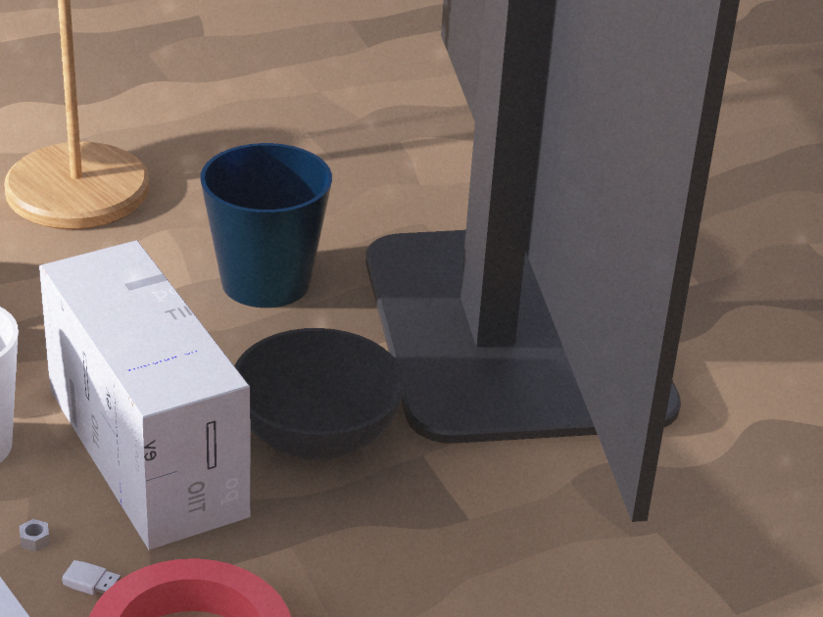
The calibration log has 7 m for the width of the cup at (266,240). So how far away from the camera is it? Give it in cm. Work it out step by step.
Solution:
7 m can't be right, so I'll go by the picture.
Real span: about 7.5 cm
Opposite edges: (207, 213), (319, 235)
Span in pixels = sqrt((319 - 207)^2 + (235 - 213)^2) = 114 px
Focal length: about 1760 px
Depth = focal length * real span / span in pixels = 1760 * 7.5 / 114 = 115.8 cm
